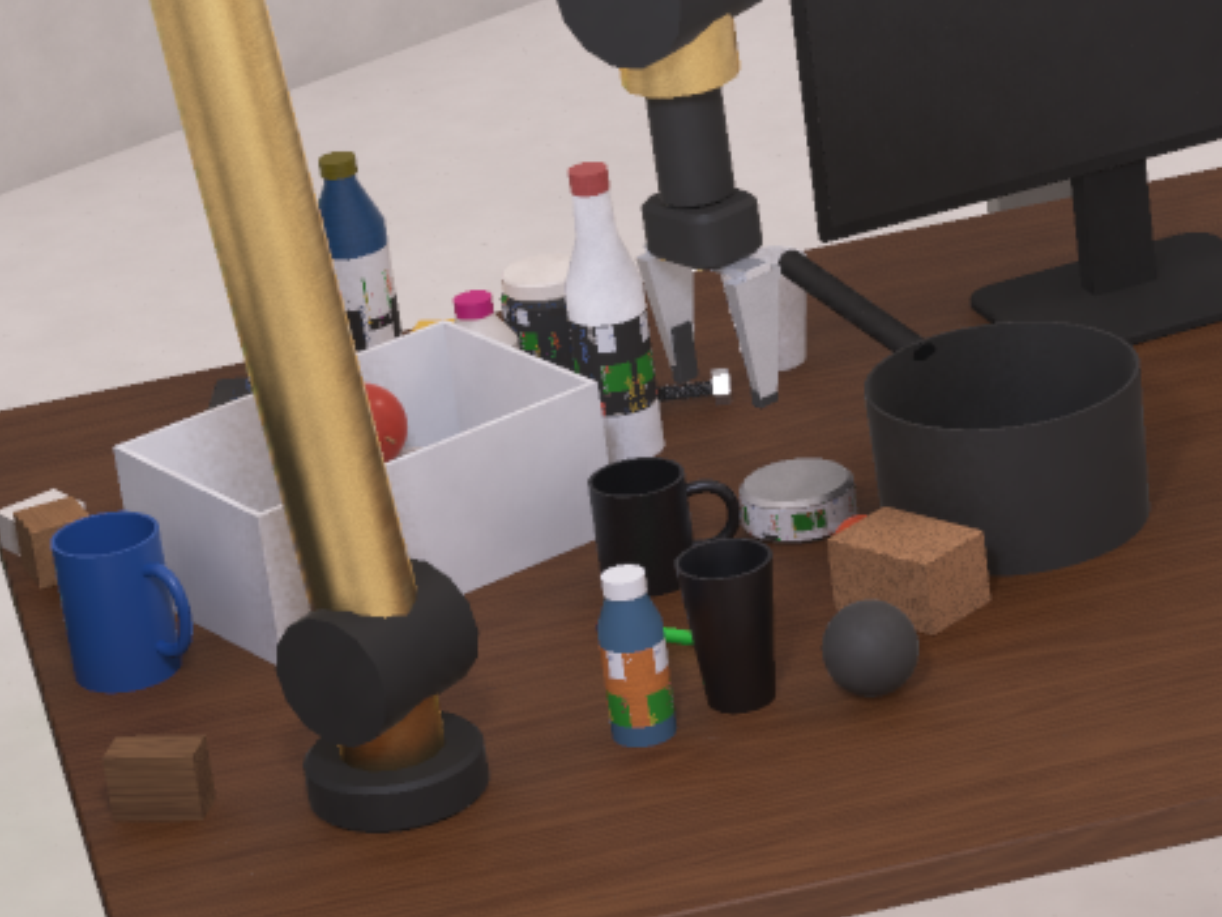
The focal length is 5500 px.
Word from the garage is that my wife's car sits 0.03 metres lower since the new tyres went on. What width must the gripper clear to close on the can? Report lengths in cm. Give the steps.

Distance from the camera ≈ 402.5 cm
Edges: (741, 509), (855, 493)
Apparent size = √((855 − 741)² + (509 − 493)²) = 115 px
Real size = distance from the camera × apparent size ÷ focal length = 402.5 × 115 ÷ 5500 = 8.4 cm
